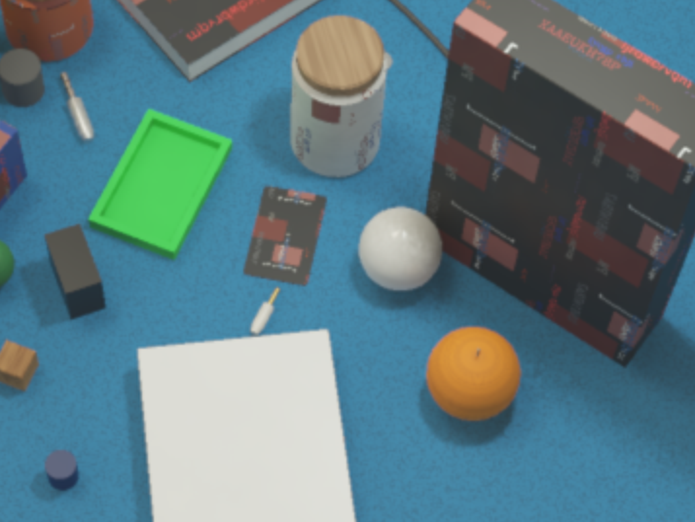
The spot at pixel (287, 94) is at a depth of 5.6ft.
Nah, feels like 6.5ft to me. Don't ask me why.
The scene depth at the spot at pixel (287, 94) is 5.6ft.
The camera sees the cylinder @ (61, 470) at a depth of 5ft.
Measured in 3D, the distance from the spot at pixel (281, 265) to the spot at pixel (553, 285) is 0.7ft.
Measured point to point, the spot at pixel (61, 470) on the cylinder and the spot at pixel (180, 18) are 1.4ft apart.
